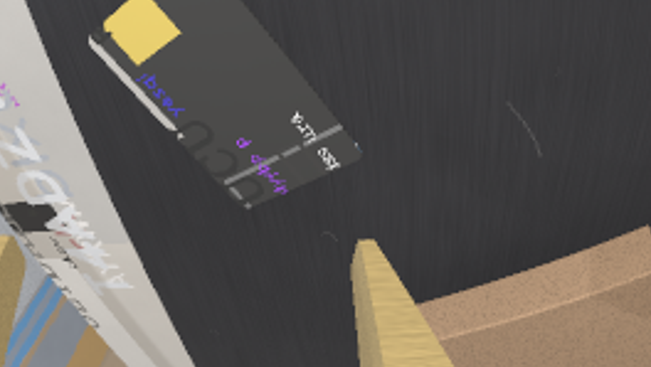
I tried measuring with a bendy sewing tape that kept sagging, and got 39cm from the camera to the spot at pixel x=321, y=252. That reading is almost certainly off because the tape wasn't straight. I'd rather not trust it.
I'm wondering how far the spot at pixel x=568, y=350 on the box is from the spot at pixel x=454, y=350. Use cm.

Around 4.8cm

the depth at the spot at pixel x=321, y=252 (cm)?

Around 21.2cm

